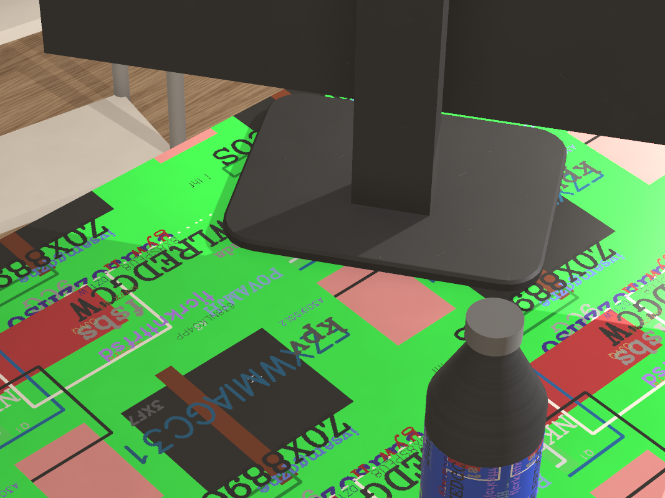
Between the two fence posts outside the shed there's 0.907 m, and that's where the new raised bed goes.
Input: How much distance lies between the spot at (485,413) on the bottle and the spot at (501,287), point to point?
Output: 0.293 m
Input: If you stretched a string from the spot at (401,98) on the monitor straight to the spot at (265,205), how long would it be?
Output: 0.132 m
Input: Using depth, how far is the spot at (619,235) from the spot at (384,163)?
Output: 0.17 m
